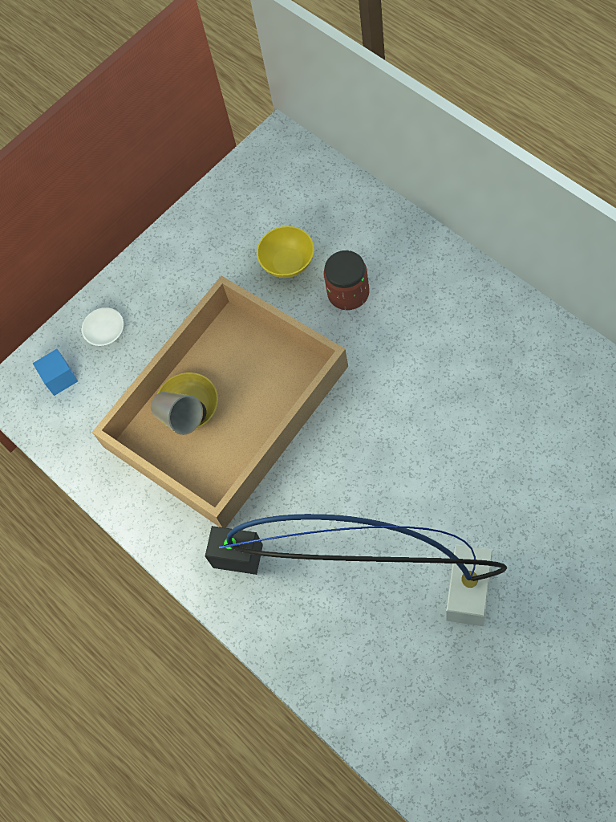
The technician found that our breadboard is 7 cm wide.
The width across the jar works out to 8 cm.
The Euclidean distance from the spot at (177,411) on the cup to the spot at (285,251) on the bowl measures 42 cm.
